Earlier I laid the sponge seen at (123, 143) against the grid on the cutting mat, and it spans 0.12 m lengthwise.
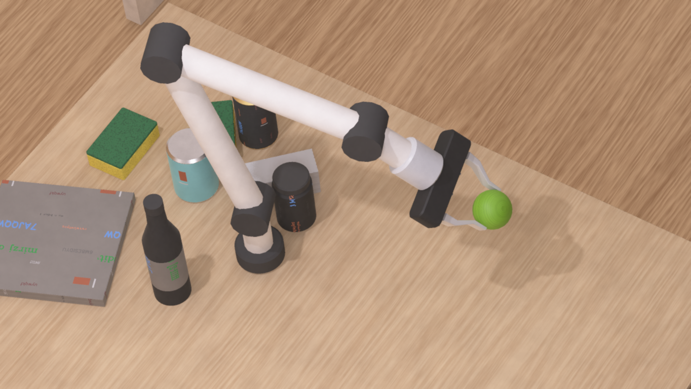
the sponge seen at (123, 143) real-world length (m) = 0.12
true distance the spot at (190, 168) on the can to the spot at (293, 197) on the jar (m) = 0.18
